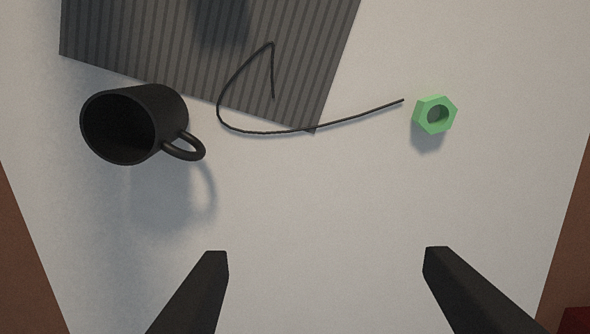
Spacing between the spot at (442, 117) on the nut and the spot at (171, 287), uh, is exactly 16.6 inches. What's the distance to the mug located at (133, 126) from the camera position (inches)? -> 13 inches
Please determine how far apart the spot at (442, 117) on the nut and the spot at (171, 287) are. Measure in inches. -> 16.6 inches
